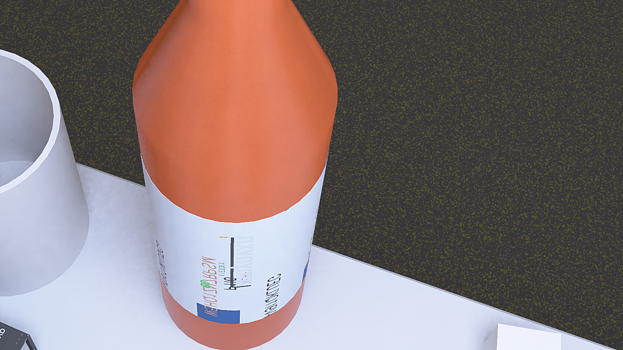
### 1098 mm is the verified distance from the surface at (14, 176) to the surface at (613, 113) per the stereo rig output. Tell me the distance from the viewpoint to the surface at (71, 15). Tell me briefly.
1419 mm.

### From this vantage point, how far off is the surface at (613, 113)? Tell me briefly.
1407 mm from the camera.

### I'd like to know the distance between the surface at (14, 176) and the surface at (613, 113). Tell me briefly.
It comes to 1098 mm.

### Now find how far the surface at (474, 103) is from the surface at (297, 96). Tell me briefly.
It comes to 1125 mm.

